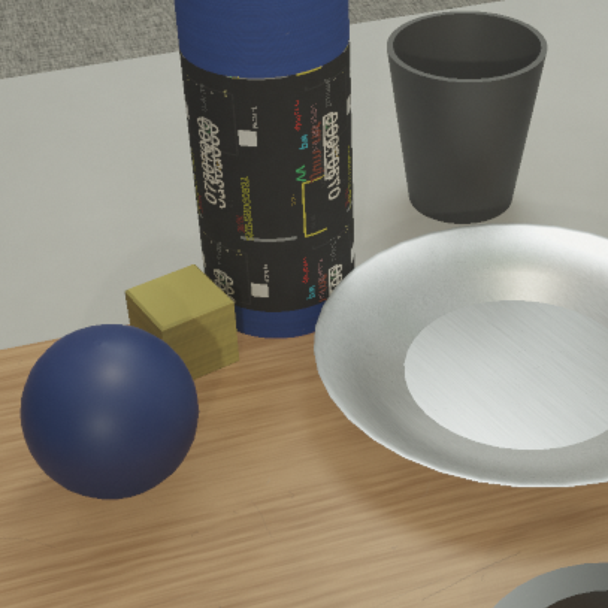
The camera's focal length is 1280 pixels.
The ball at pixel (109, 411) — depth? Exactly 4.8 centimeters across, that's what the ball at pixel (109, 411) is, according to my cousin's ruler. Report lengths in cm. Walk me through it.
Actual size ≈ 4.8 cm, as given
Edge pixels: (21, 411), (197, 411)
Apparent size = 197 − 21 = 176 px
Distance = focal length × actual size / apparent size = 1280 × 4.8 / 176 = 34.9 cm
